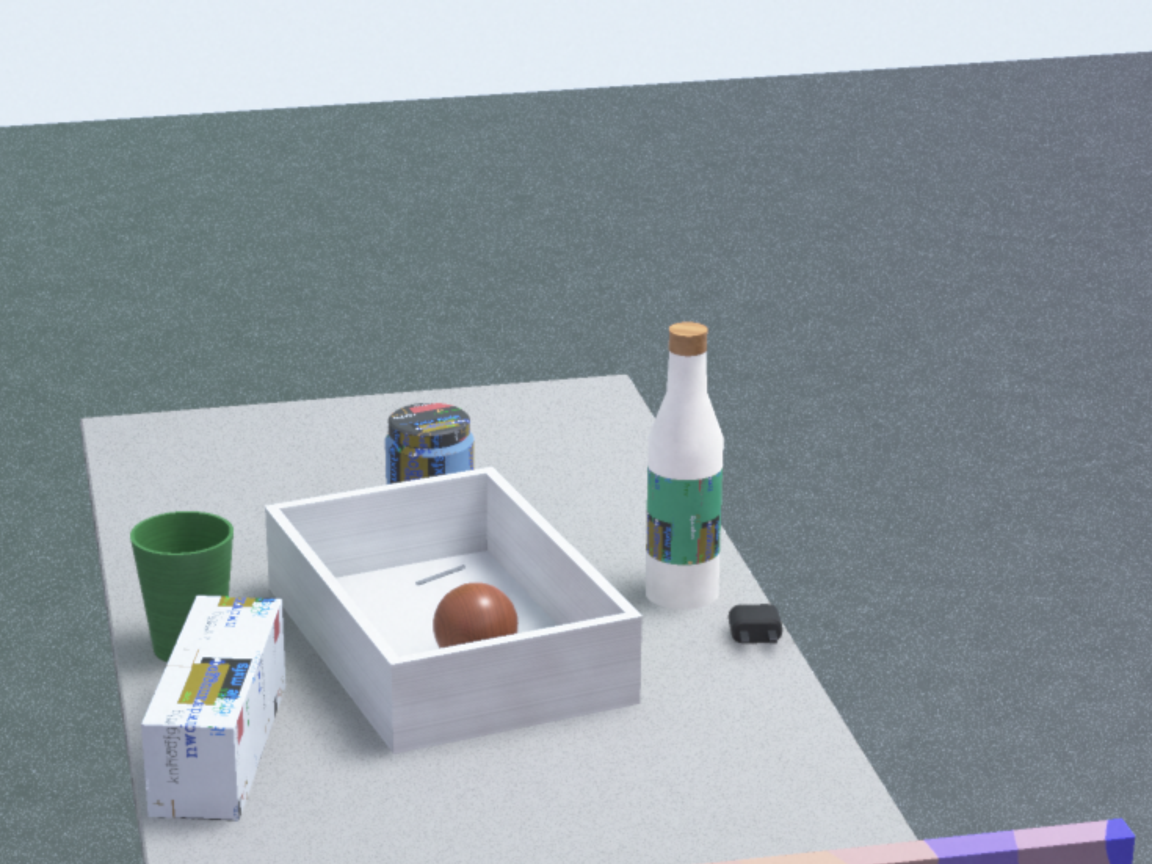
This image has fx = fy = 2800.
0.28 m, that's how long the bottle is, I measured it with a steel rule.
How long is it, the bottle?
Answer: 0.28 m.
